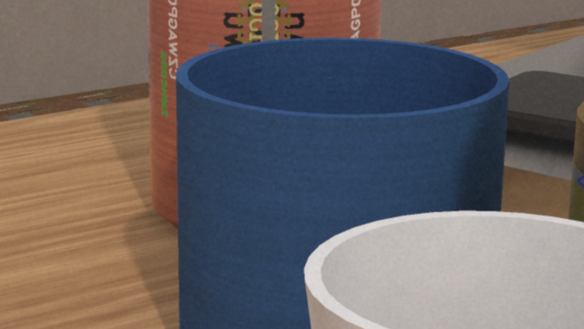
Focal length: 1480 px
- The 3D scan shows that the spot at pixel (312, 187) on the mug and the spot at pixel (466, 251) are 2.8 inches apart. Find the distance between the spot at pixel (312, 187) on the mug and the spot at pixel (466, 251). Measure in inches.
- 2.8 inches
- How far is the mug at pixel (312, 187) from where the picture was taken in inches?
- ~14.4 inches
